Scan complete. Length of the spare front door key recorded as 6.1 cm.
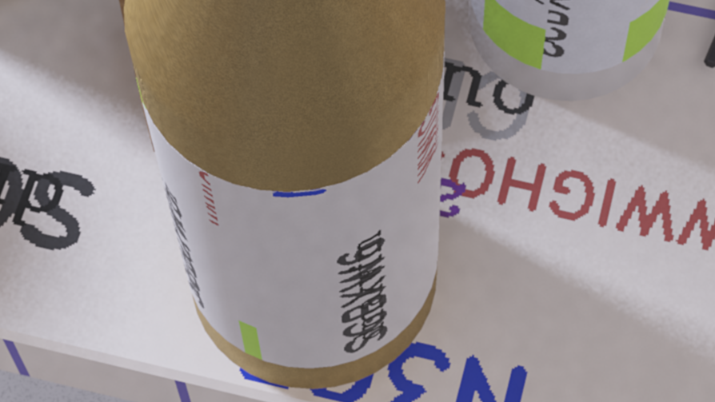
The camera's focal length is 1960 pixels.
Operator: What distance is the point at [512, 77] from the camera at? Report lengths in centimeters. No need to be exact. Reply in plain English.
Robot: The point at [512, 77] sits 53 cm from the camera.
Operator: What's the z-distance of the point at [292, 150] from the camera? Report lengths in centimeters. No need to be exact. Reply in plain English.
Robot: The camera is separated from the point at [292, 150] by 38 cm.
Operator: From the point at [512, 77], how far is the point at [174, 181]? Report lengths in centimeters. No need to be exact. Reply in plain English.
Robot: Straight-line distance, the point at [512, 77] to the point at [174, 181]: 14 cm.
